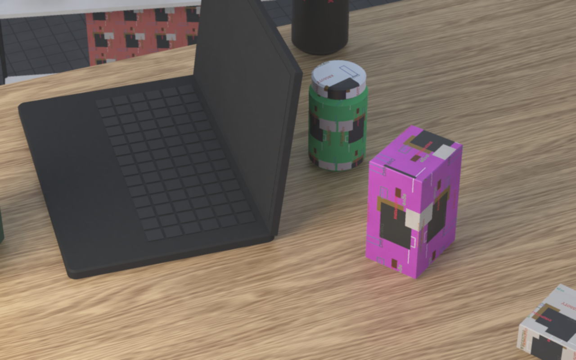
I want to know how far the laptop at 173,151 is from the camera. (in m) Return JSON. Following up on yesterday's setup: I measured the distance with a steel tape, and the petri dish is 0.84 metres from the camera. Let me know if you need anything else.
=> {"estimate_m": 1.66}
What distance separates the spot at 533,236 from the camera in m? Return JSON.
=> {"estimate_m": 1.57}
